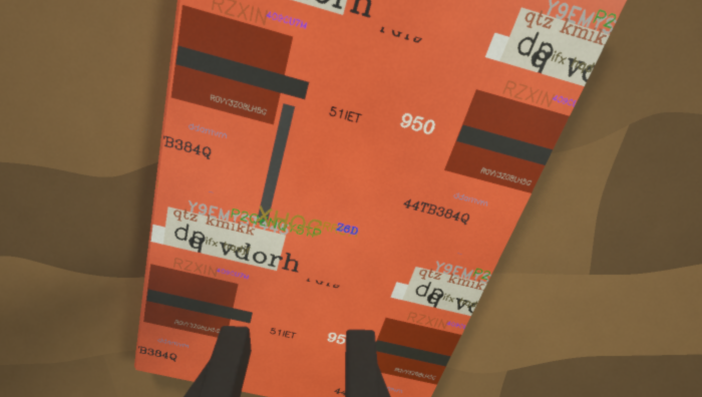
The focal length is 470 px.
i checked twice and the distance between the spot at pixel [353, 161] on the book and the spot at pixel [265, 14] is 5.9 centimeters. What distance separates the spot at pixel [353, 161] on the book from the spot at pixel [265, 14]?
5.9 centimeters

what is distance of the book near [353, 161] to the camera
around 17.6 centimeters

